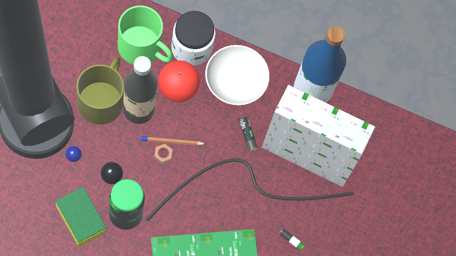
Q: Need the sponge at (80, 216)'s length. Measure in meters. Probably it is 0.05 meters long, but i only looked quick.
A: 0.1 meters.
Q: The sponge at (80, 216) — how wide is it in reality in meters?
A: 0.06 meters.
